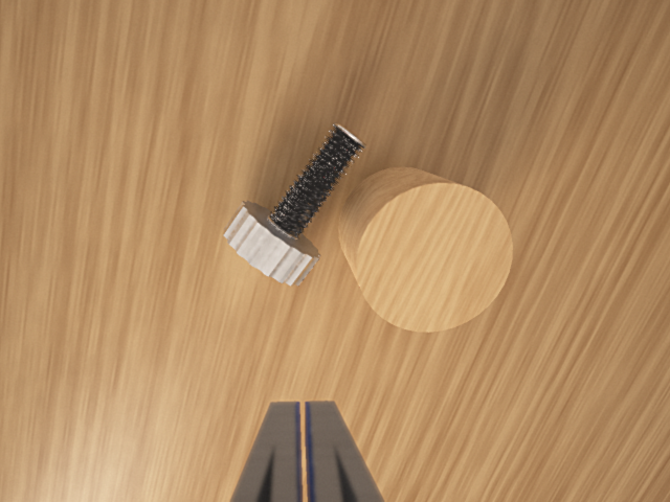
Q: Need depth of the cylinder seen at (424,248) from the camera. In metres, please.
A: 0.147 metres
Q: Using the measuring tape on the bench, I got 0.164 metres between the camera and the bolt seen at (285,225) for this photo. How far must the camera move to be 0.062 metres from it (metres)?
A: 0.102 metres
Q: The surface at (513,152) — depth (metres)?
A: 0.193 metres
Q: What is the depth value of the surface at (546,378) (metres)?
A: 0.23 metres
